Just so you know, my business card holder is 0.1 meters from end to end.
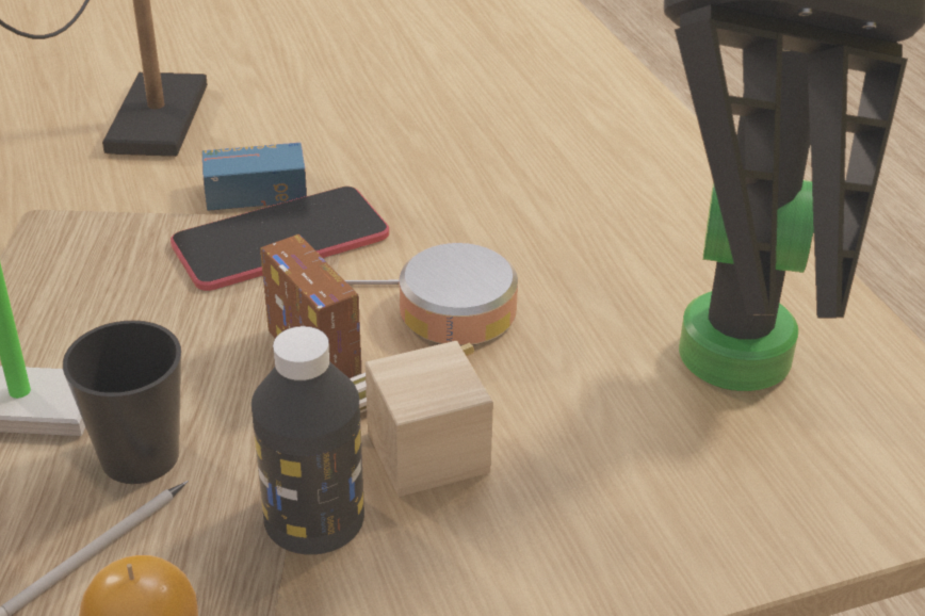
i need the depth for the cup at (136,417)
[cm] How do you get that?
Physical size ~ 10.0 cm
Endpoints: (121, 321), (121, 482)
Size in the image = 482 - 321 = 161 px
Focal length ~ 1320 px
Distance = focal length * physical size / size in the image = 1320 * 10.0 / 161 = 82.0 cm
